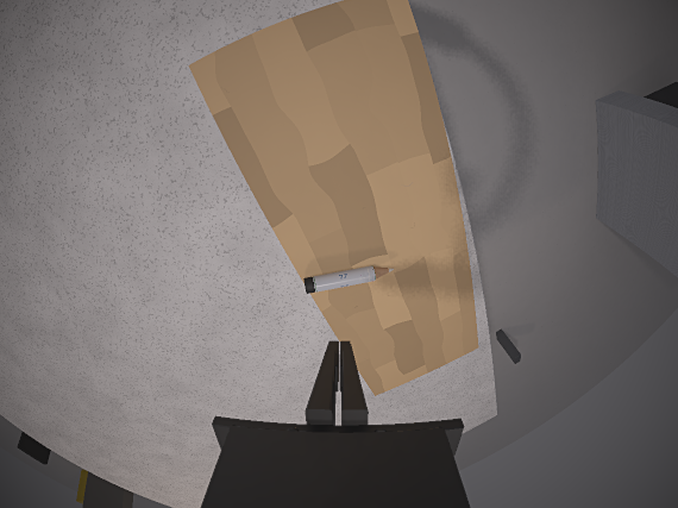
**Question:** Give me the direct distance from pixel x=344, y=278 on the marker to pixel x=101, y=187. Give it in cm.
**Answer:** 27.6

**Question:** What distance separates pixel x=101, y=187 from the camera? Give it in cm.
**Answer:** 25.5

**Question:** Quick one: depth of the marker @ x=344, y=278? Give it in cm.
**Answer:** 35.1

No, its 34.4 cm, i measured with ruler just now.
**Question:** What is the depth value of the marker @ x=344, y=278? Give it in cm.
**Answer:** 34.4

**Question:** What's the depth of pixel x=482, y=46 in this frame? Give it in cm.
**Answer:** 87.6

